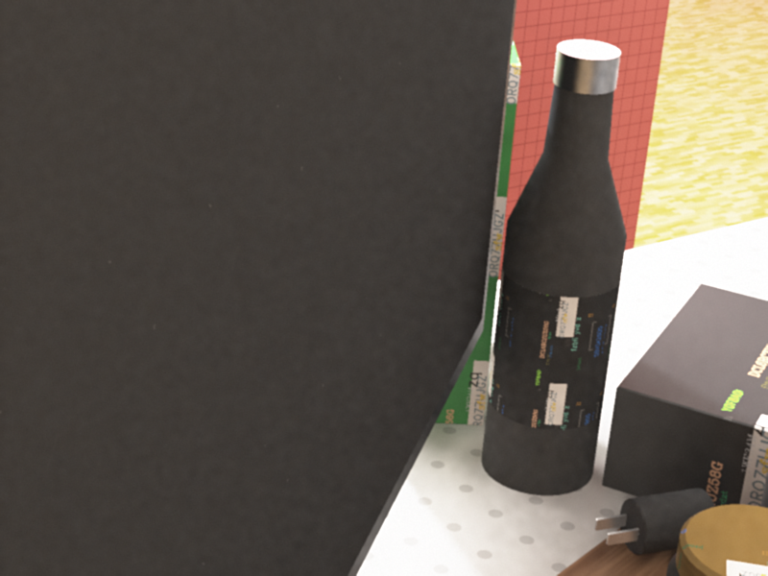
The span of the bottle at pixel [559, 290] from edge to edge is 6 cm.
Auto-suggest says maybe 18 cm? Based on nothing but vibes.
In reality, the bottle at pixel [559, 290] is 6 cm wide.
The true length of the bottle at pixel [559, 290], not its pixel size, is 24 cm.
